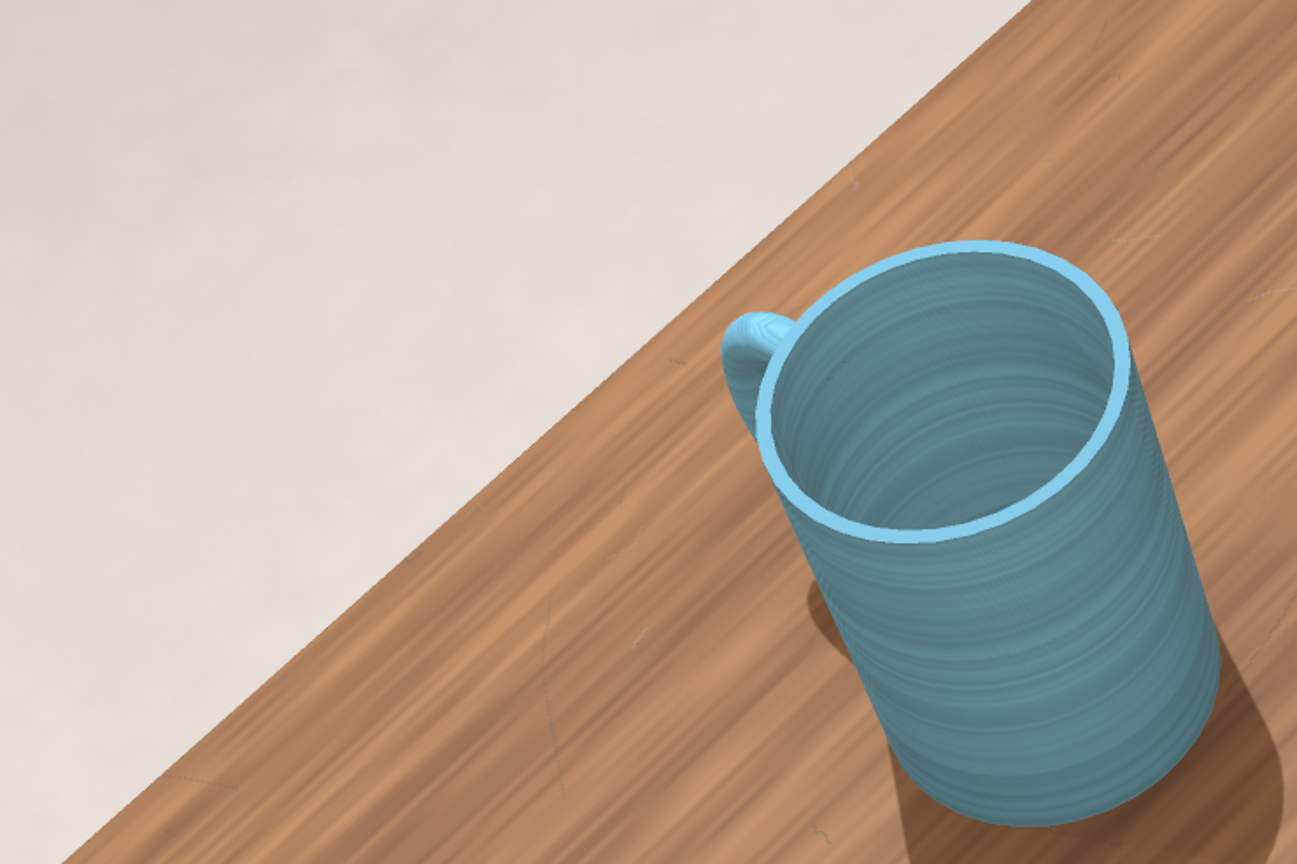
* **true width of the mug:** 7.1 centimetres
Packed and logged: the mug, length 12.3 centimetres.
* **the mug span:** 12.3 centimetres
